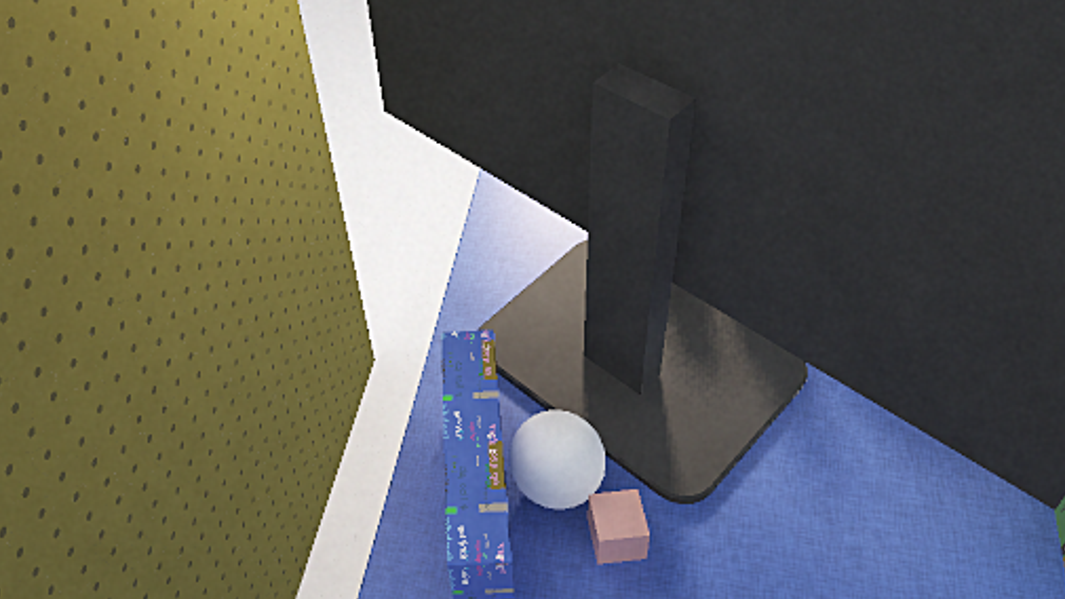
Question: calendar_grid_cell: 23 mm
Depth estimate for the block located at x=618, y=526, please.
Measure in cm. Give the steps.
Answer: True size: about 3.6 cm
Opposite edges: (591, 529), (646, 523)
Size in the image = sqrt((646 - 591)^2 + (529 - 523)^2) = 55 px
Focal length: about 950 px
Depth = focal length * true size / size in the image = 950 * 3.6 / 55 = 62.2 cm
